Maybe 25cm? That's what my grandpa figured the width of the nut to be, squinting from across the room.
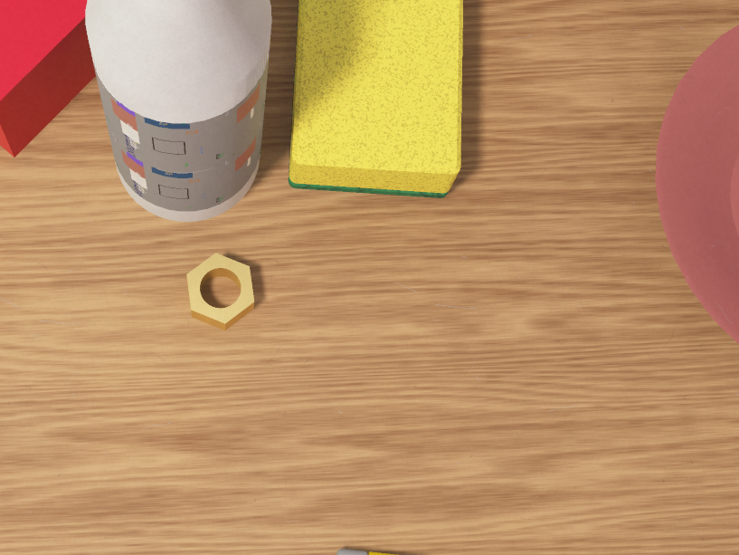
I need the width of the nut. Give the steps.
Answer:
Distance from the camera ≈ 54.5 cm
Endpoints: (189, 295), (251, 287)
Size in pixels = √((251 − 189)² + (295 − 287)²) = 63 px
Focal length ≈ 1350 px
True size = distance from the camera × size in pixels ÷ focal length = 54.5 × 63 ÷ 1350 = 2.5 cm
